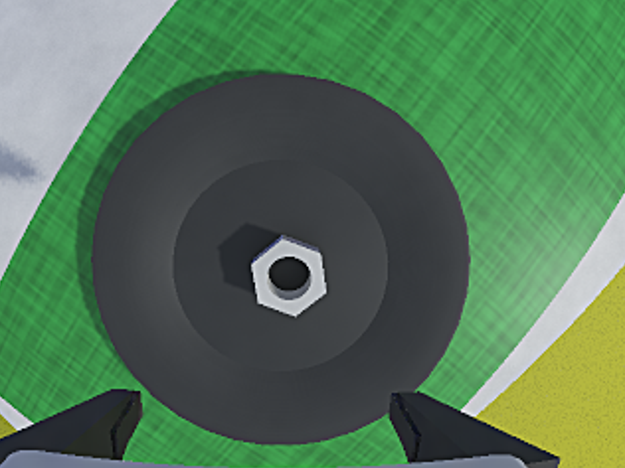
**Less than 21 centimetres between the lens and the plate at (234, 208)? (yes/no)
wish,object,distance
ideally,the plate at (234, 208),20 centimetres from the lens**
no

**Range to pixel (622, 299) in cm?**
98 centimetres

